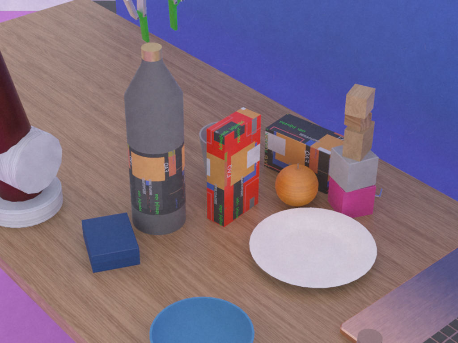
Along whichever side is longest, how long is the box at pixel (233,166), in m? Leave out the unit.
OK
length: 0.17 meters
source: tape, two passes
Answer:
0.17
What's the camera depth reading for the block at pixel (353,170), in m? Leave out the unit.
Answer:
1.3
